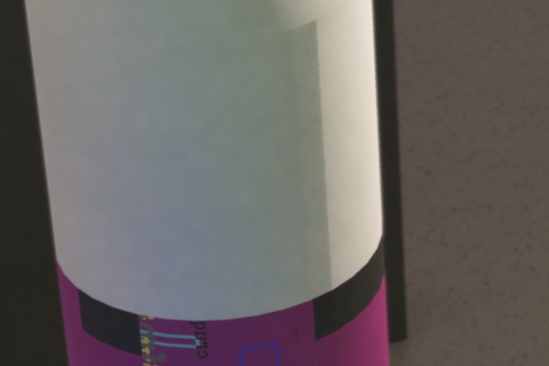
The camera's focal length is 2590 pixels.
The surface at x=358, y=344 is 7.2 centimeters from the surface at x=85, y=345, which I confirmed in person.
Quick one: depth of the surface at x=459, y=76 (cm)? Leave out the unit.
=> 249.6
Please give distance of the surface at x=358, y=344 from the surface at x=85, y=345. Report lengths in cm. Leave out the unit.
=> 7.2
